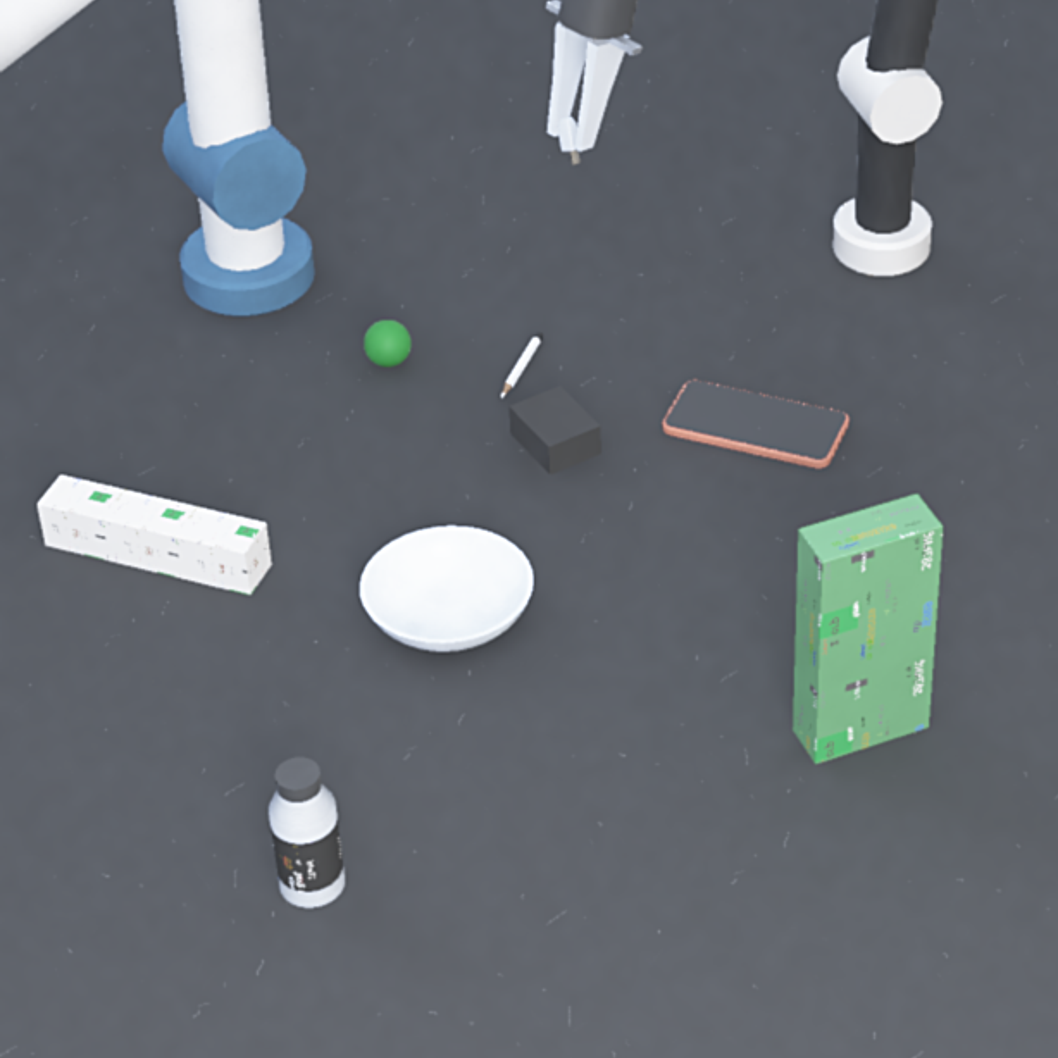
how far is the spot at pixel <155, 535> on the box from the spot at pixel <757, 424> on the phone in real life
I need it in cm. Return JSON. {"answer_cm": 50}
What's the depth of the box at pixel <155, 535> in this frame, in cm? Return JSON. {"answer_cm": 216}
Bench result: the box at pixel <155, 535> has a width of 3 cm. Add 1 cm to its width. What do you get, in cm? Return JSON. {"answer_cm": 4}
